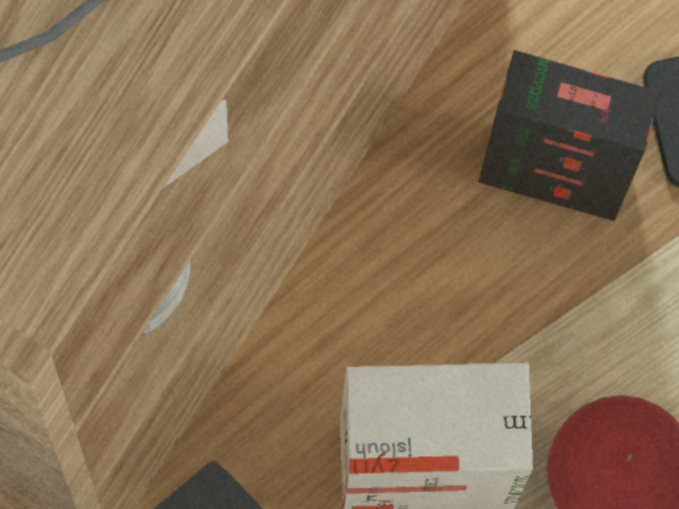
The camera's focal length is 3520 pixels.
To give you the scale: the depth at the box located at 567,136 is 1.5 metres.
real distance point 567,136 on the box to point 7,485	0.3 metres
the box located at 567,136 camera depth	1.5 metres
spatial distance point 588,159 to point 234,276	0.2 metres
